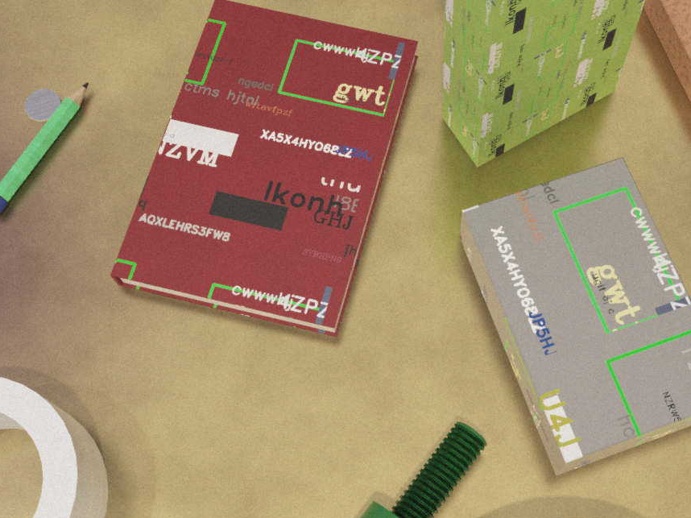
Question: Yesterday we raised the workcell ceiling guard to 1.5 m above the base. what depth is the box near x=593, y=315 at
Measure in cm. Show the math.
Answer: Actual size ~ 14.2 cm
Endpoints: (544, 183), (649, 441)
Size in pixels = sqrt((649 - 544)**2 + (441 - 183)**2) = 279 px
Focal length ~ 1000 px
Depth = focal length * actual size / size in pixels = 1000 * 14.2 / 279 = 50.9 cm
